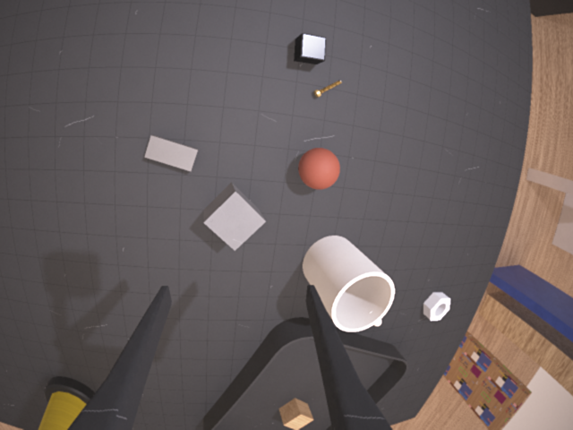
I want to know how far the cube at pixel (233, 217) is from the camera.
25.6 centimetres

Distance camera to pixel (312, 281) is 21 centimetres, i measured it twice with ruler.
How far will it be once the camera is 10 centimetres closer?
11 centimetres

